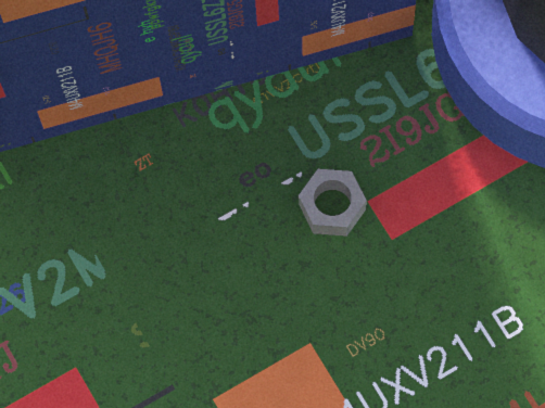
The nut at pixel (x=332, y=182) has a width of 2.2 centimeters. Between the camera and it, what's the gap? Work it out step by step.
Real span = 2.2 cm (your figure)
Edges: (298, 199), (364, 204)
Span in pixels = √((364 − 298)² + (204 − 199)²) = 66 px
Focal length ≈ 2050 px
Depth = focal length × real span ÷ span in pixels = 2050 × 2.2 ÷ 66 = 68.3 cm
